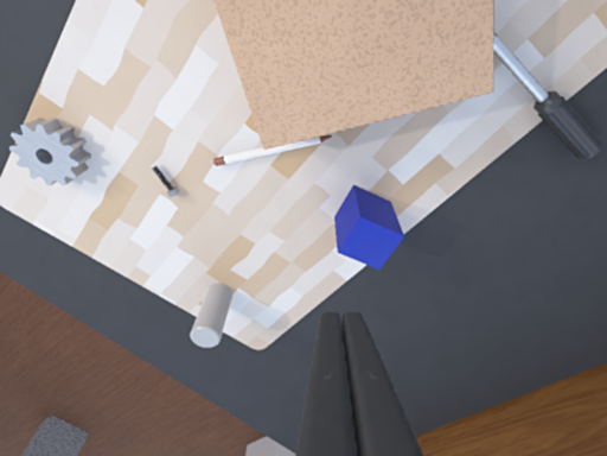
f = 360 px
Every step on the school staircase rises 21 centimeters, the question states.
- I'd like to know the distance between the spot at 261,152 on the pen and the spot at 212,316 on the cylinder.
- 17.4 centimeters
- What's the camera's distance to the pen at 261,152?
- 32 centimeters
